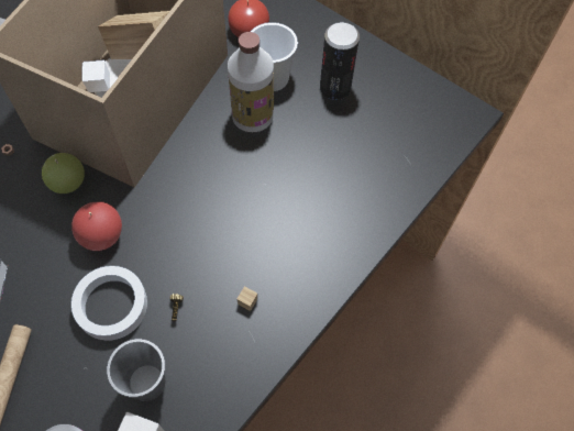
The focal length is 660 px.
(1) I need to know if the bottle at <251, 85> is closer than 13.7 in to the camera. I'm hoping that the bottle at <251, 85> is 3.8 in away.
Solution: no
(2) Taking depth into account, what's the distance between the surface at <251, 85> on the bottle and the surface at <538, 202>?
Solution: around 40.7 in
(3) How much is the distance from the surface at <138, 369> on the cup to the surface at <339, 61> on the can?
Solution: around 21.5 in
